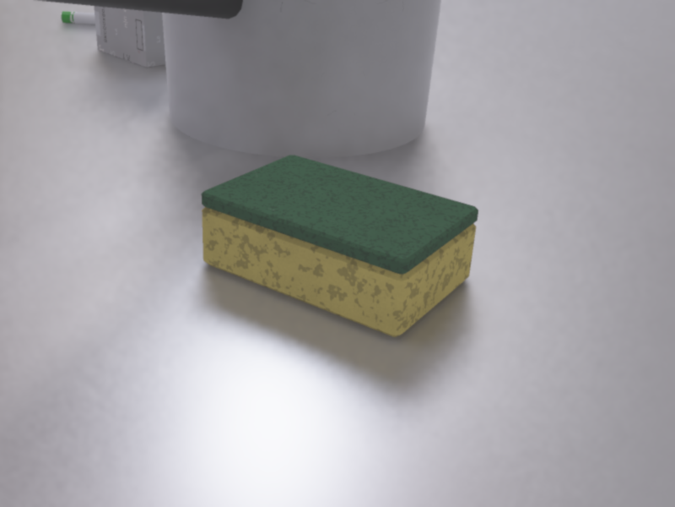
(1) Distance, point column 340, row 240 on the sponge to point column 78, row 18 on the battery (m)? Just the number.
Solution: 0.556
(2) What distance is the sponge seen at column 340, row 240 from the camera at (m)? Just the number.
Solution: 0.28
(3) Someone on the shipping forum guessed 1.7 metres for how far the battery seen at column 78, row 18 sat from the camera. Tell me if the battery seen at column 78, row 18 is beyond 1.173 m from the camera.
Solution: No
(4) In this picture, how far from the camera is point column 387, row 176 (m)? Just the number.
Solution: 0.427
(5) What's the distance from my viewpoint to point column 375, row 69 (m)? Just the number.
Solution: 0.434
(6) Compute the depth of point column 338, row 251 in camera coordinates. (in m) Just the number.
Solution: 0.281
